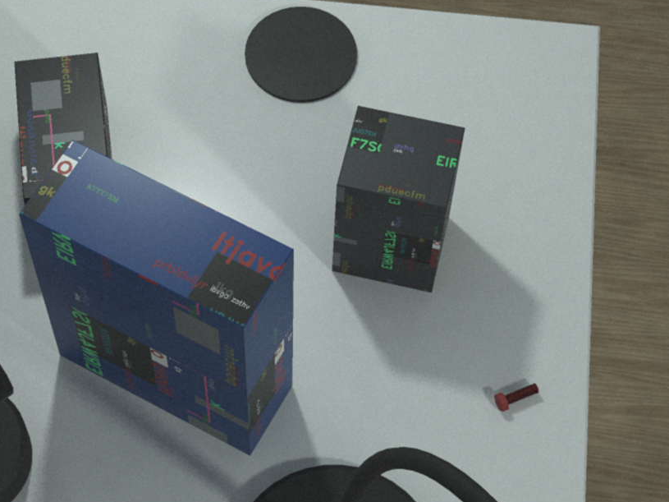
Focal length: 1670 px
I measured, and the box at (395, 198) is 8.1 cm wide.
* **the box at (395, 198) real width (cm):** 8.1
